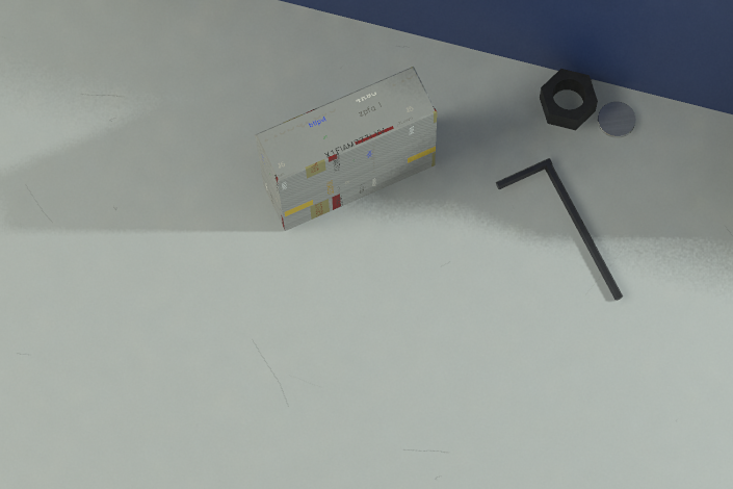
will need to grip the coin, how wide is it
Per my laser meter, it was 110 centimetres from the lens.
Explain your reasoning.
Distance ≈ 110.0 cm (your figure)
Opposite edges: (598, 120), (635, 120)
Span in the image = 635 - 598 = 37 px
Focal length ≈ 2150 px
Physical span = distance * span in the image / focal length = 110.0 * 37 / 2150 = 1.9 cm
